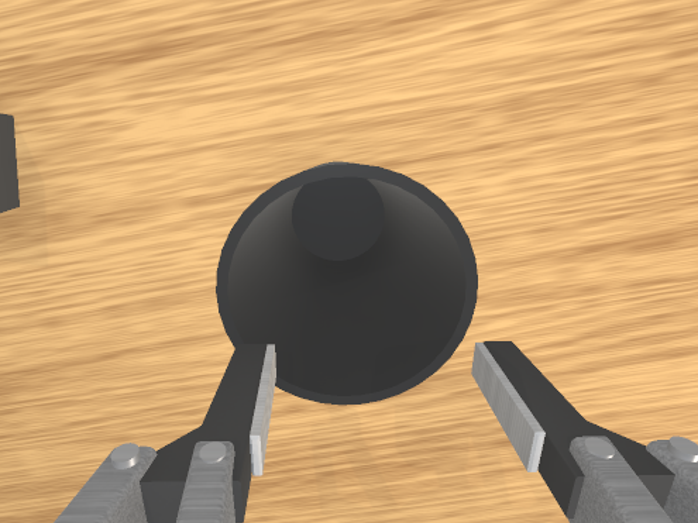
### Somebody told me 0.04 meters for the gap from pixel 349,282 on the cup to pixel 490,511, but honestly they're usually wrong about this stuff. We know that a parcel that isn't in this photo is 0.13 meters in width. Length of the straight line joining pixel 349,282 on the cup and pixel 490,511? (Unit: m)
0.175 m

